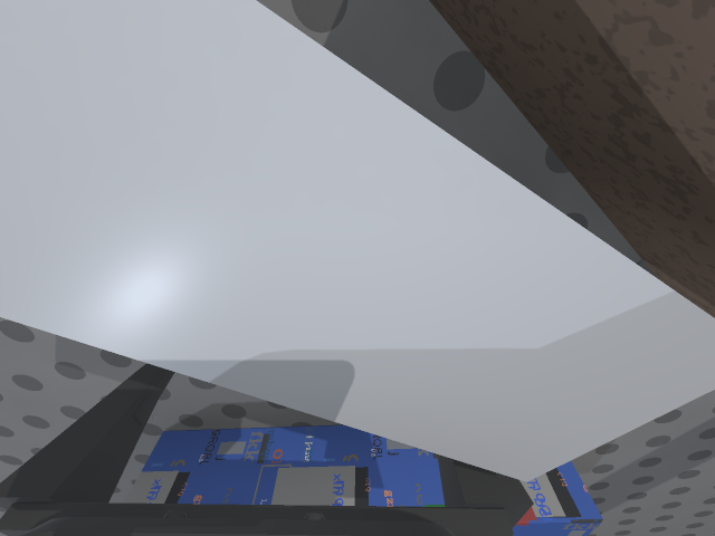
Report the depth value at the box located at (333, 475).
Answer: approx. 16.6 centimetres
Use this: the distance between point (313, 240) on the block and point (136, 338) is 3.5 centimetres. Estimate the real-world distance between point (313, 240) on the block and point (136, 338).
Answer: 3.5 centimetres
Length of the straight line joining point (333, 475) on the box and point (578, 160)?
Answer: approx. 18.5 centimetres
